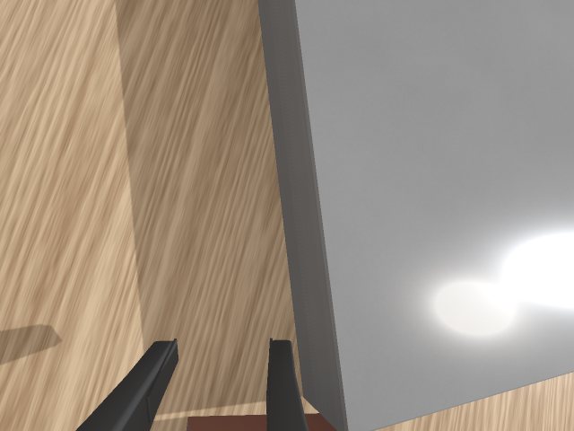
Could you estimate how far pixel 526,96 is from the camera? I'd say 14.8 cm.
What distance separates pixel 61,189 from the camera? 13 cm, roughly.
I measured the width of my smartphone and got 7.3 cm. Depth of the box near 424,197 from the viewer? Close to 12.9 cm.
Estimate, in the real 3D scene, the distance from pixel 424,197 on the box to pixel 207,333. That's roughly 9 cm.
